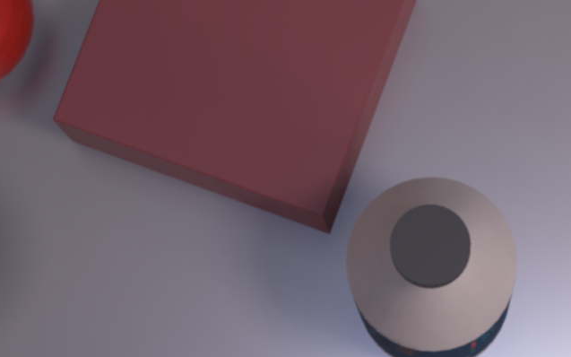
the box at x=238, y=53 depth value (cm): 105.1
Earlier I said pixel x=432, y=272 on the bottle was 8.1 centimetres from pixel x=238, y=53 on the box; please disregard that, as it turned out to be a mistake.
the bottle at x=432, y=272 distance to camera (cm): 90.6
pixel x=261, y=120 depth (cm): 104.6
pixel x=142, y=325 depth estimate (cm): 109.5
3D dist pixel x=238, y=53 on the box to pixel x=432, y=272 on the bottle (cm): 18.5
